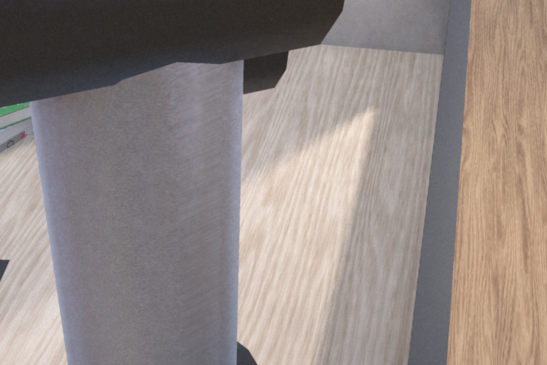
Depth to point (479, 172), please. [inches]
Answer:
about 90.7 in
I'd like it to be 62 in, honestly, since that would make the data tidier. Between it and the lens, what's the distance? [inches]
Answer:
about 90.7 in
